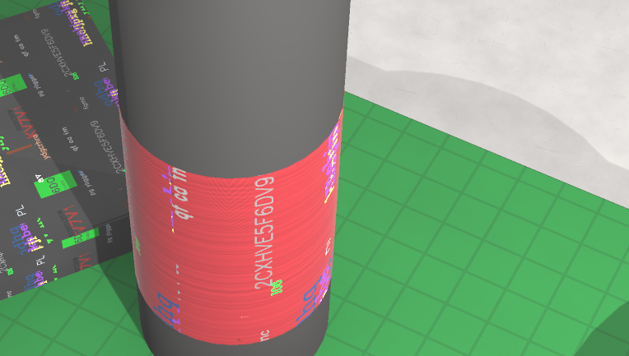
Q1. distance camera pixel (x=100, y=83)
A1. ~30.8 inches.

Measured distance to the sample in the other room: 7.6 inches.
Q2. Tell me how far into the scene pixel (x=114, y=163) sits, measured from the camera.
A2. ~29.6 inches.

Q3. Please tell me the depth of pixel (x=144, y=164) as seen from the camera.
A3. ~23.7 inches.

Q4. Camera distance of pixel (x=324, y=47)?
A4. ~21.9 inches.

